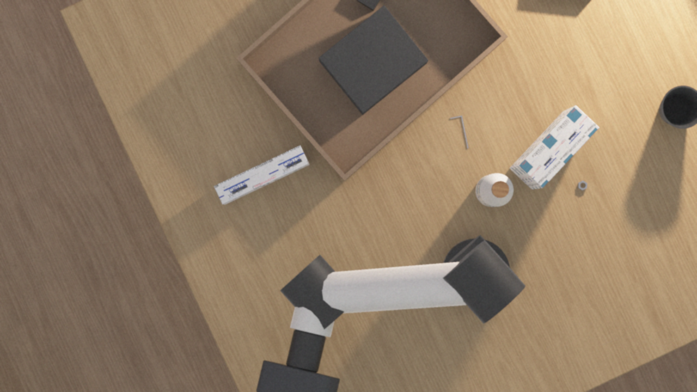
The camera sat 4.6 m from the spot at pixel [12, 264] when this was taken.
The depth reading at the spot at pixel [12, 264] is 4.6 m.
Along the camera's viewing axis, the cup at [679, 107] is 3.9 m out.
